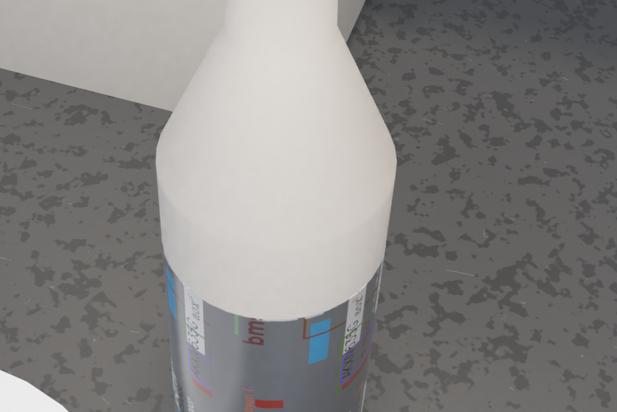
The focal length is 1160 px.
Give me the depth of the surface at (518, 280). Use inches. ~22.7 inches
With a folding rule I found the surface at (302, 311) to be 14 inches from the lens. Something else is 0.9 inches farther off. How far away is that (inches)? 14.9 inches
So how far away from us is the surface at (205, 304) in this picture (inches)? ~14.2 inches
